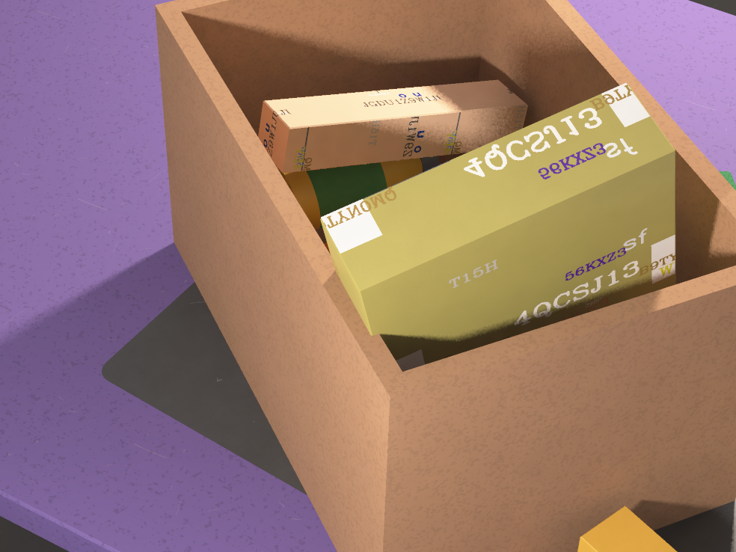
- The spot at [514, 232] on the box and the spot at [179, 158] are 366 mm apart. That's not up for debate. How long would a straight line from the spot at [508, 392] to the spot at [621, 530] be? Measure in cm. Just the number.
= 16
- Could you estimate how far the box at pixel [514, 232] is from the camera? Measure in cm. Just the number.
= 92.6
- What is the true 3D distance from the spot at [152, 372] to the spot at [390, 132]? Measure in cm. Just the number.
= 24
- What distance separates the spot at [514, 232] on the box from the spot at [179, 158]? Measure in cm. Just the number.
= 36.6
